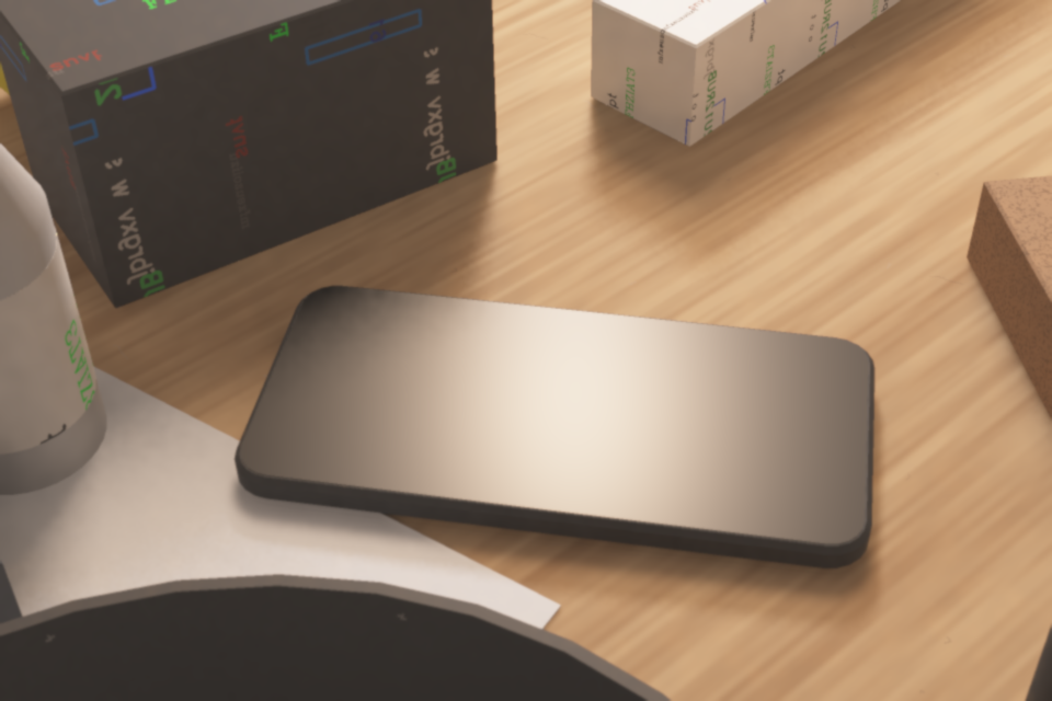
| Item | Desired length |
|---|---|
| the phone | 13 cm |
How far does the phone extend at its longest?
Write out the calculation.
Depth ≈ 40.6 cm
Endpoints: (264, 382), (872, 458)
Size in the image = √((872 - 264)² + (458 - 382)²) = 613 px
Focal length ≈ 1580 px
Actual size = depth · size in the image / focal length = 40.6 · 613 / 1580 = 15.8 cm
